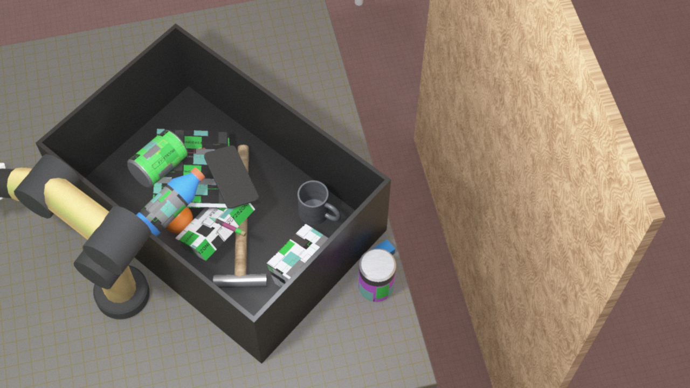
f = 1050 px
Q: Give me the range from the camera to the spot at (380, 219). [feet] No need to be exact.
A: Approx. 7 feet.
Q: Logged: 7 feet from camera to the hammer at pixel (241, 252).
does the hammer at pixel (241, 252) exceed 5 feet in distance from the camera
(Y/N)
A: Y.
